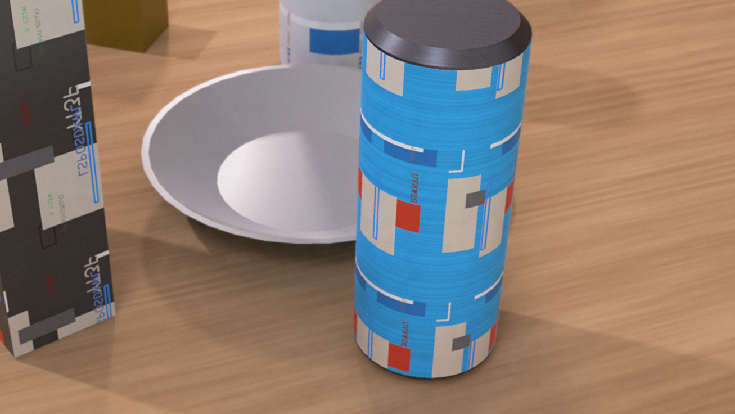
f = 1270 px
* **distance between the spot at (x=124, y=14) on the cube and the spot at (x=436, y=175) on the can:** 290 millimeters
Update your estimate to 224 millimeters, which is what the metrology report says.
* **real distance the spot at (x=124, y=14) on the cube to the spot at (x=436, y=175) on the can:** 224 millimeters
